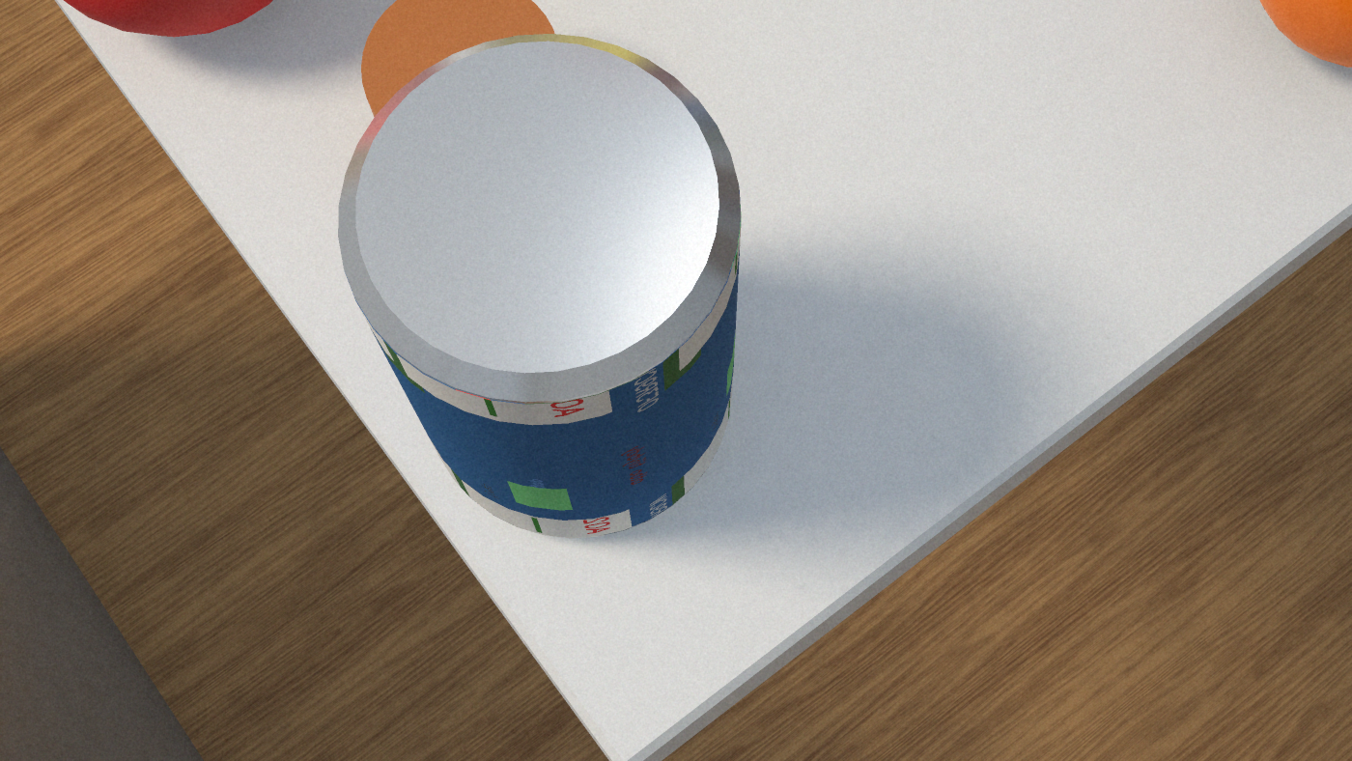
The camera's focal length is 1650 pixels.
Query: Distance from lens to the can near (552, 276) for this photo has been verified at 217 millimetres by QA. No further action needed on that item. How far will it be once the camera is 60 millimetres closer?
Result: 157 millimetres
